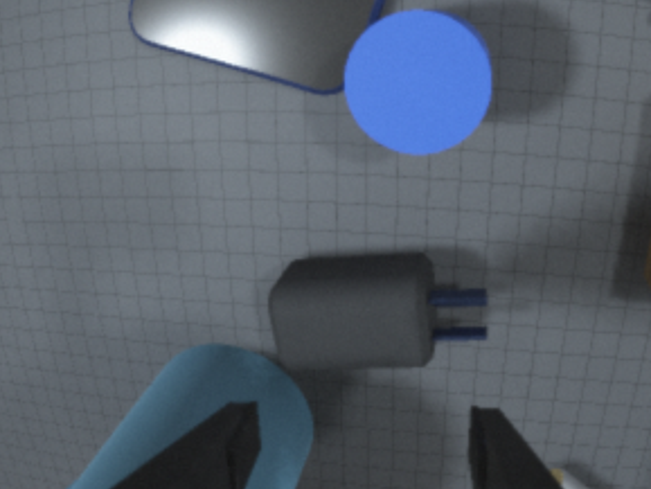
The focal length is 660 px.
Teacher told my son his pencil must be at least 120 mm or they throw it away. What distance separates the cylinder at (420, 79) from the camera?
The range from the camera to the cylinder at (420, 79) is 152 mm.
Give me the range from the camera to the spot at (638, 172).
Measured from the camera, the spot at (638, 172) is 185 mm away.
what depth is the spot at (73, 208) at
The camera depth at the spot at (73, 208) is 236 mm.
